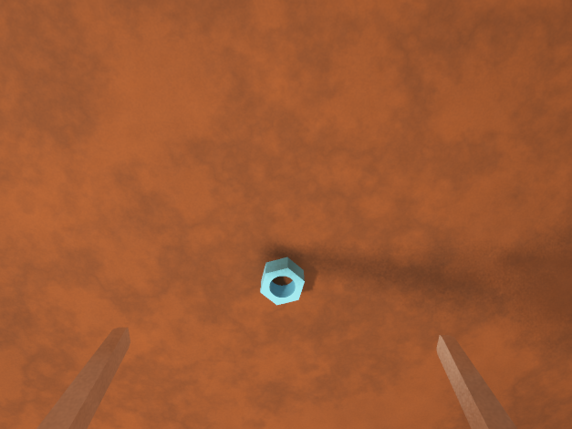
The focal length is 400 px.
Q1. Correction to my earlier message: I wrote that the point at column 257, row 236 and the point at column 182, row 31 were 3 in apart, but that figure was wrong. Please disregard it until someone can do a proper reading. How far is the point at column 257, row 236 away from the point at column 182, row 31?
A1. About 3.1 in

